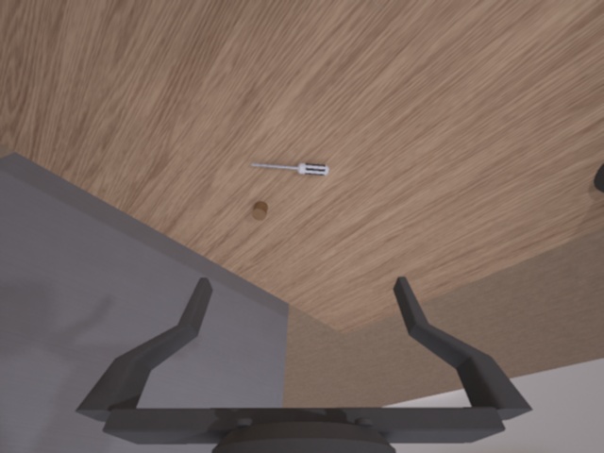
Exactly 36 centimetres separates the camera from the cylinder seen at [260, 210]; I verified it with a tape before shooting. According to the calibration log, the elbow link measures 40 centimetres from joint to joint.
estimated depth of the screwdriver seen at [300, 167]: 32 centimetres.
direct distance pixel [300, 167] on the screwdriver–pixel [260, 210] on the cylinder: 9 centimetres.
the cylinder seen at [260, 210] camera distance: 36 centimetres.
